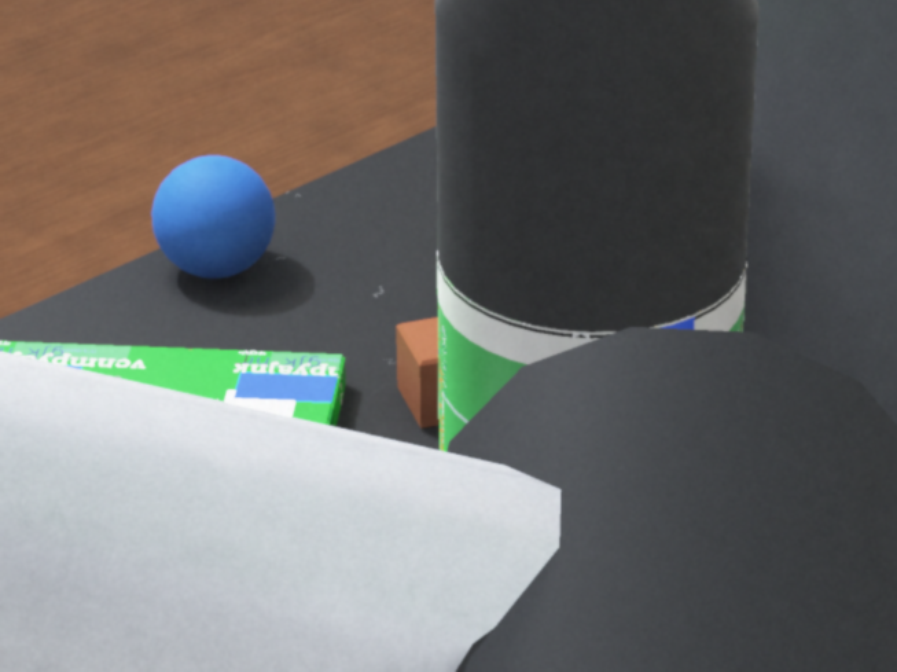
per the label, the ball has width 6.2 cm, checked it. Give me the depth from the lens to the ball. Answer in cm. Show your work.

Real span ≈ 6.2 cm (your figure)
Opposite edges: (170, 174), (256, 259)
Apparent span = √((256 - 170)² + (259 - 174)²) = 121 px
Focal length ≈ 2840 px
Distance from the camera = focal length · real span / apparent span = 2840 · 6.2 / 121 = 145.5 cm
